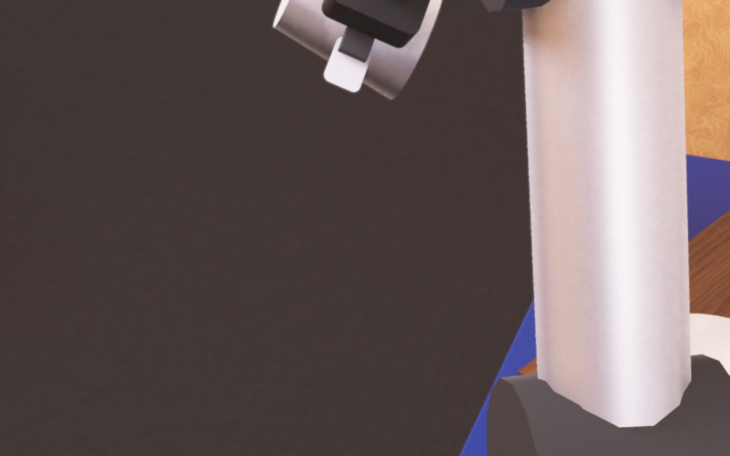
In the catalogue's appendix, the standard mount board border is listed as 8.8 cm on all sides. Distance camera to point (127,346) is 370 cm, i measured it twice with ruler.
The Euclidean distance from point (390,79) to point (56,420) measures 213.3 cm.
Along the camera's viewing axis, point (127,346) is 370 cm out.
